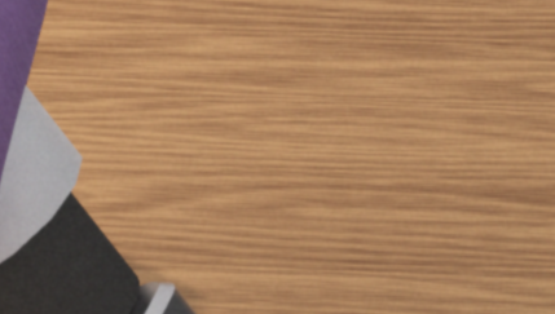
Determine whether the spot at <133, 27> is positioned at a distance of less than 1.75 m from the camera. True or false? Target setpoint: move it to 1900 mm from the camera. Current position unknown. False.
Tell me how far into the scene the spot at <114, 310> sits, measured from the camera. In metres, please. 1.52
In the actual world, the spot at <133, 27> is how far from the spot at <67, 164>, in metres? 0.64
